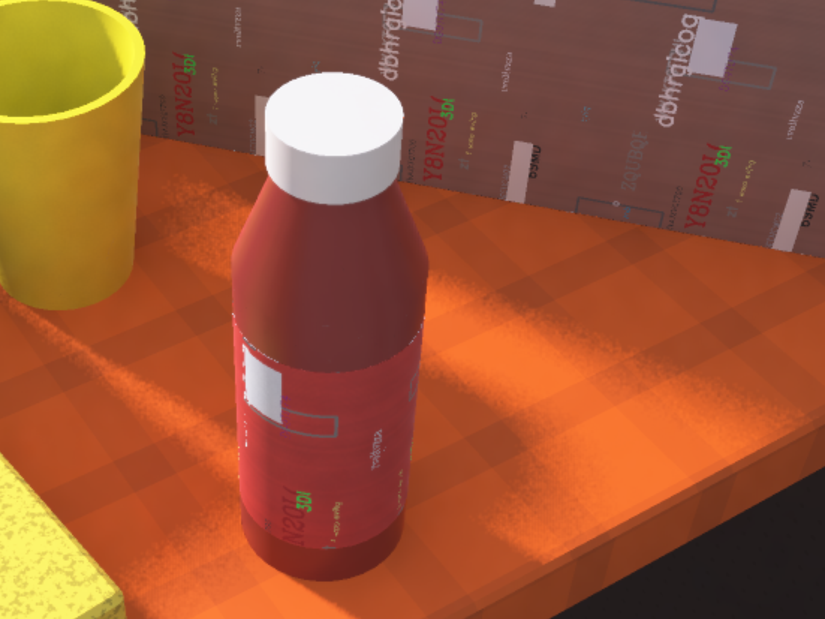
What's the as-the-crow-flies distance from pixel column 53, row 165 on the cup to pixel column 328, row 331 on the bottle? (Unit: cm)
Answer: 13.2 cm.
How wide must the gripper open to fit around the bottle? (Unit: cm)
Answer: 4.5 cm.
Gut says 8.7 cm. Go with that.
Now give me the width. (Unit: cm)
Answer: 4.5 cm.
